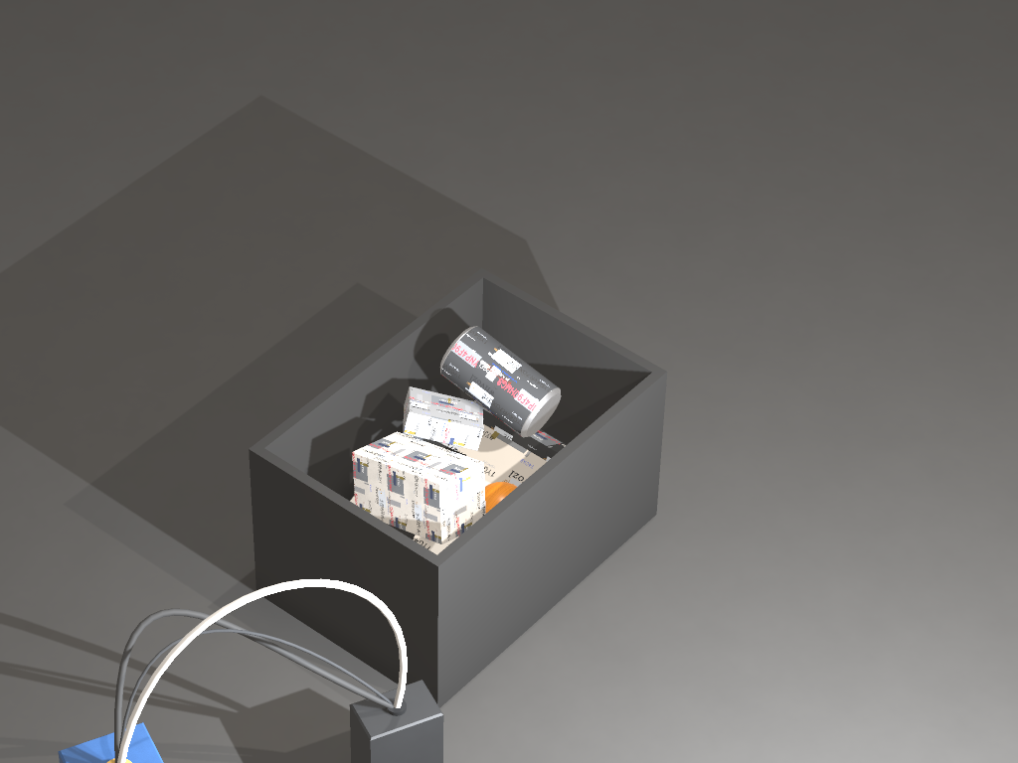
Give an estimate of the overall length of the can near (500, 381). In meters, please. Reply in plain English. The overall length of the can near (500, 381) works out to 0.13 m.
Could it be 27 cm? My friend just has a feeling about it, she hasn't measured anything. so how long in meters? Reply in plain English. Along its longest axis, the can near (500, 381) measures 0.13 m.
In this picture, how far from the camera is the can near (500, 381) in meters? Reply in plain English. Measured from the camera, the can near (500, 381) is 3.26 m away.
